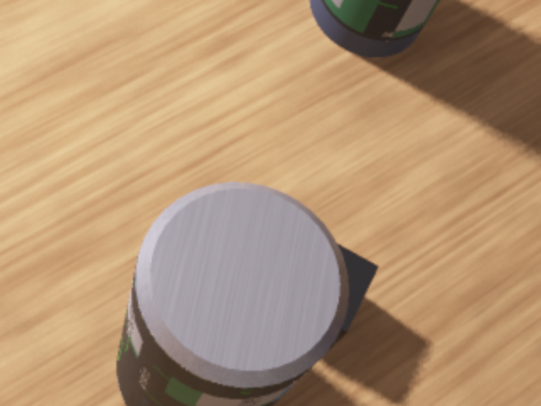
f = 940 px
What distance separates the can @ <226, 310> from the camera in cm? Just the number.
27.8
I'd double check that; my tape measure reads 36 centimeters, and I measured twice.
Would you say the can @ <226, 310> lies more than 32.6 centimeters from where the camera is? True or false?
true
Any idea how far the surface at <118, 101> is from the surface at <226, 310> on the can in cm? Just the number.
23.9
